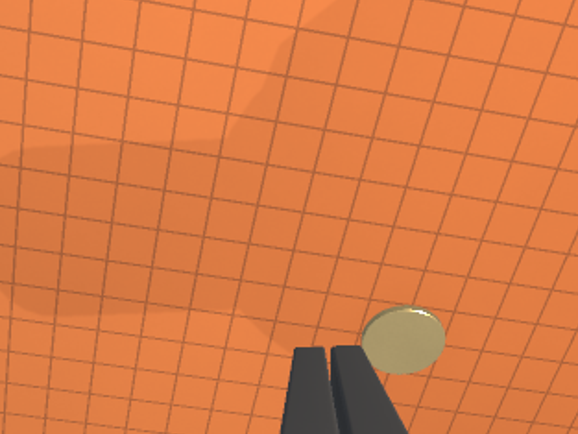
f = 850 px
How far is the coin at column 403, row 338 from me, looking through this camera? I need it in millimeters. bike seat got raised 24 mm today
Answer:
Roughly 193 mm
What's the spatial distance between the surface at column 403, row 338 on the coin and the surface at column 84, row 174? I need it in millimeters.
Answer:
Roughly 80 mm
